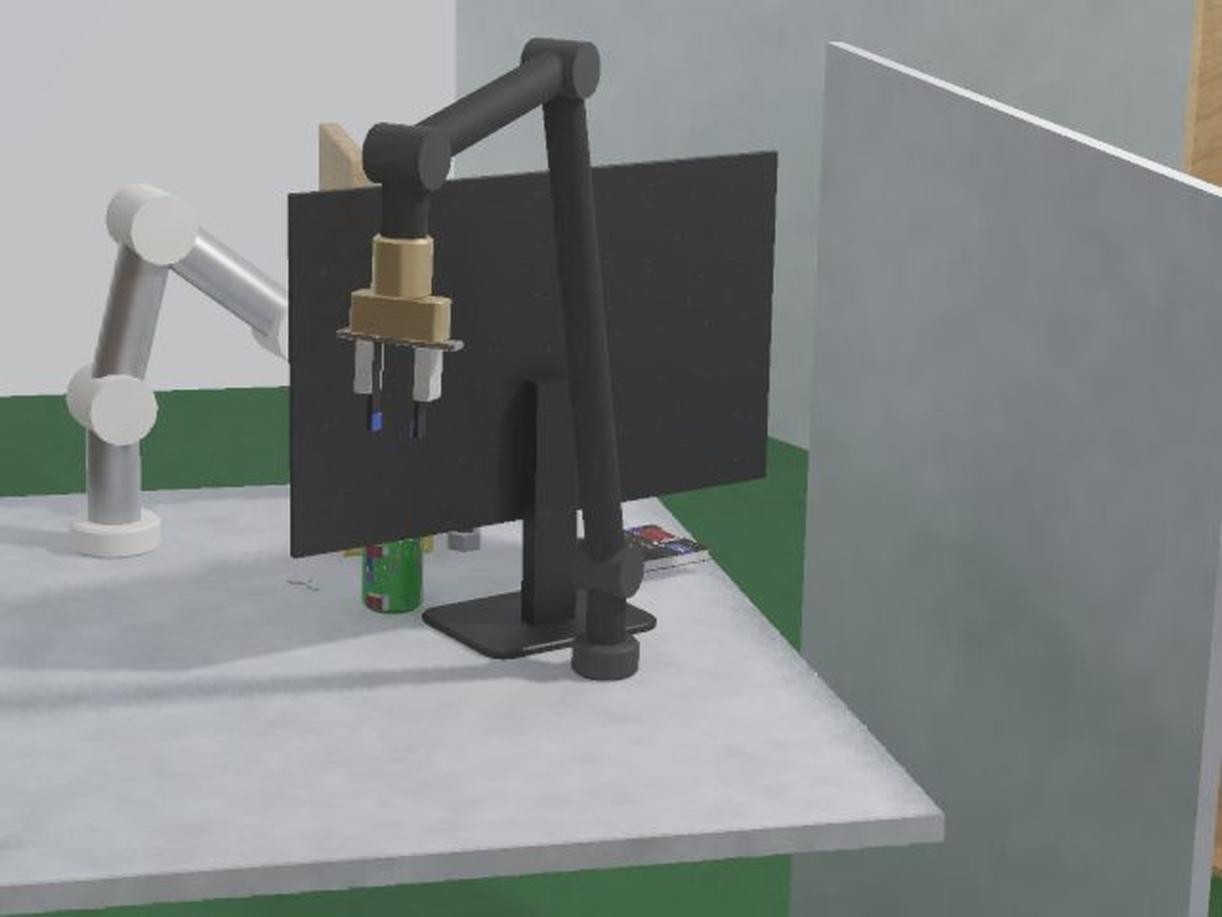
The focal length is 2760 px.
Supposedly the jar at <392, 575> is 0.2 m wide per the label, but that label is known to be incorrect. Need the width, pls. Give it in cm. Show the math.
Distance ≈ 303.8 cm
Endpoints: (363, 575), (421, 575)
Size in the image = 421 - 363 = 58 px
Actual size = distance · size in the image / focal length = 303.8 · 58 / 2760 = 6.4 cm
